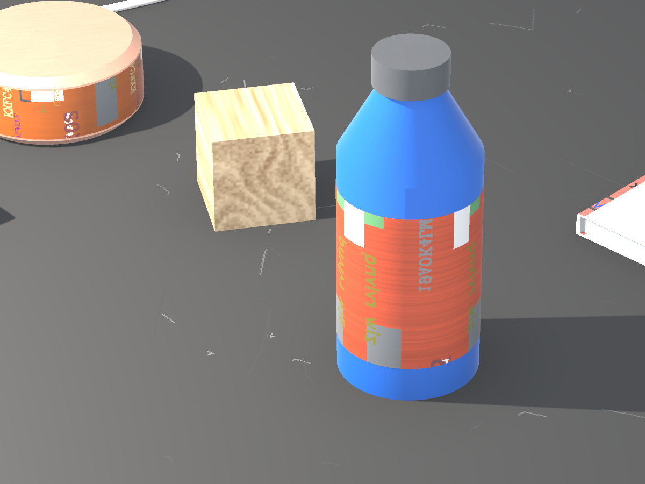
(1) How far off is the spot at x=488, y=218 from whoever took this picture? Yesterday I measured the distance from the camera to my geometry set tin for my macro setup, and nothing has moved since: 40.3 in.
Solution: 47.8 in
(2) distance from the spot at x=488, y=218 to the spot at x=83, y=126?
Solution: 7.6 in
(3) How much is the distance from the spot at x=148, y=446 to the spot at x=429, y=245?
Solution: 5.2 in
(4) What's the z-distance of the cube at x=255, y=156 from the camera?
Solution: 46.9 in
